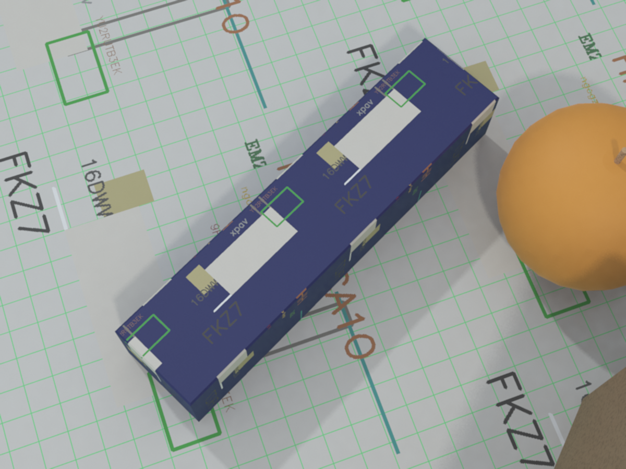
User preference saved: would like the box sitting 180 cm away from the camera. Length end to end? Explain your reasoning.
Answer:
Depth ≈ 42.3 cm
Edges: (155, 378), (462, 68)
Size in pixels = sqrt((462 - 155)^2 + (378 - 68)^2) = 436 px
Focal length ≈ 1030 px
True size = depth * size in pixels / focal length = 42.3 * 436 / 1030 = 17.9 cm
